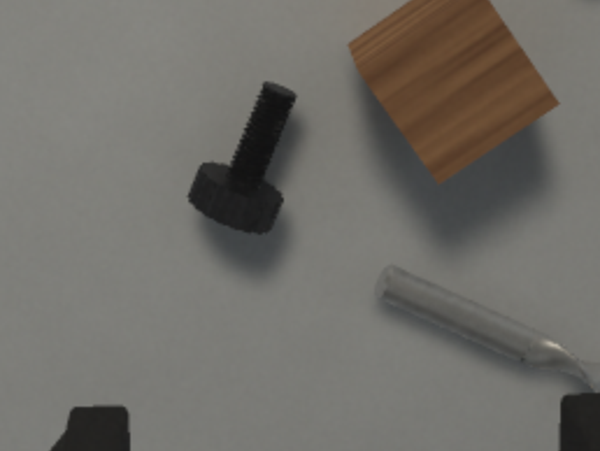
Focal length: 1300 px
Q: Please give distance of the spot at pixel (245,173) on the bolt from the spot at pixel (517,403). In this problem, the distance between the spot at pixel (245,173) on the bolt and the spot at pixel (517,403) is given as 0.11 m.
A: 0.11 m.
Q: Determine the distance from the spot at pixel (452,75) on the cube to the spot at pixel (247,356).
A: Roughly 0.11 m.
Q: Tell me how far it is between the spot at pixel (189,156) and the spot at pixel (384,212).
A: Roughly 0.057 m.
